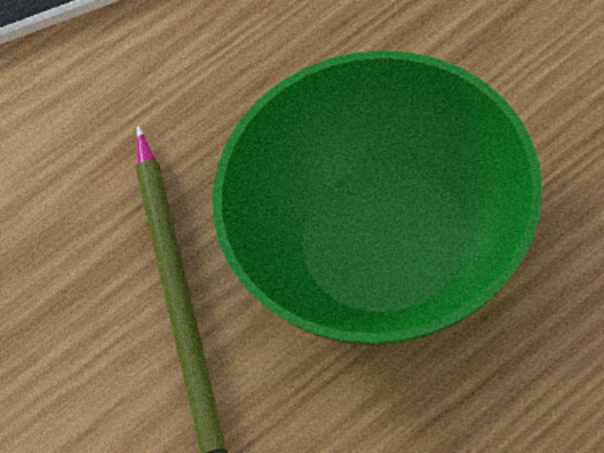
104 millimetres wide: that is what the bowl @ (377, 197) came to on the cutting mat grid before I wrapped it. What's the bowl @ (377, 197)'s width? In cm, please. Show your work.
True size = 10.4 cm (given)
No estimate is needed, so the answer is 10.4 cm.
